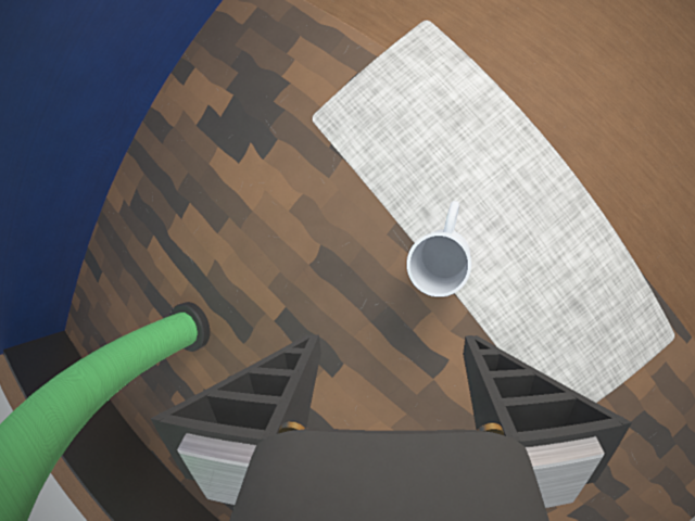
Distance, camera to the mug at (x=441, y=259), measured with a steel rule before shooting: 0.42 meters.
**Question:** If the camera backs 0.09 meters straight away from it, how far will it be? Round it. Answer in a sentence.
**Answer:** Going by the figure you gave, it's 0.51 meters.

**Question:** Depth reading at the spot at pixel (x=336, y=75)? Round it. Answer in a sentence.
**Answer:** The z-distance from the camera to the spot at pixel (x=336, y=75) is 0.44 meters.

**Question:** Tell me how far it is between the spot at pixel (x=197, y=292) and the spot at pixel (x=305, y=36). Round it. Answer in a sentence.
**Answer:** The vector from the spot at pixel (x=197, y=292) to the spot at pixel (x=305, y=36) has a length of 0.42 meters.

